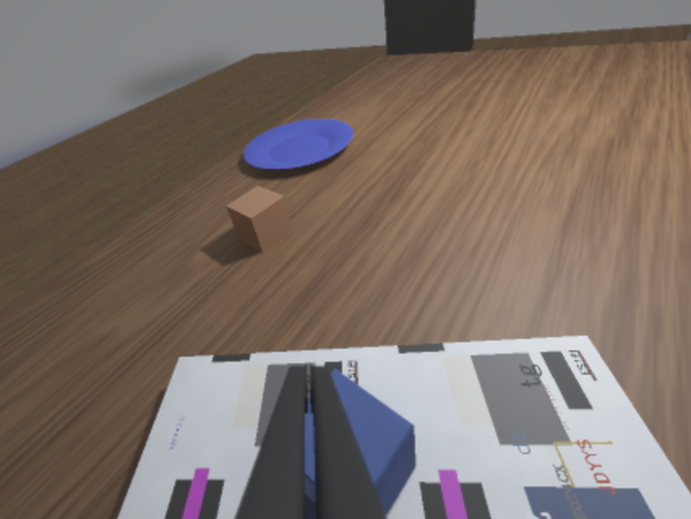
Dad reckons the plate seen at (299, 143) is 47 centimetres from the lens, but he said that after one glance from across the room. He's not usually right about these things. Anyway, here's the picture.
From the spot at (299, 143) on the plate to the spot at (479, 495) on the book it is 45 centimetres.
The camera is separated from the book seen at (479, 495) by 18 centimetres.
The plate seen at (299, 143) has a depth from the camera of 52 centimetres.
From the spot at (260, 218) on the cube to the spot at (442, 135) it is 28 centimetres.
